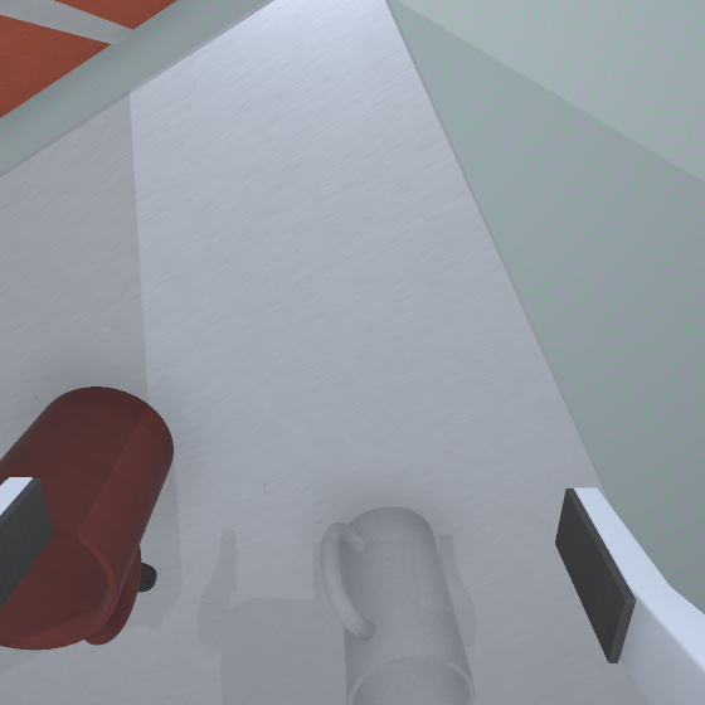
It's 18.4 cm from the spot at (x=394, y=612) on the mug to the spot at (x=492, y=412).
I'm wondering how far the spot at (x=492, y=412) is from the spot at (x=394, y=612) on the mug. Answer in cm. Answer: 18.4 cm.
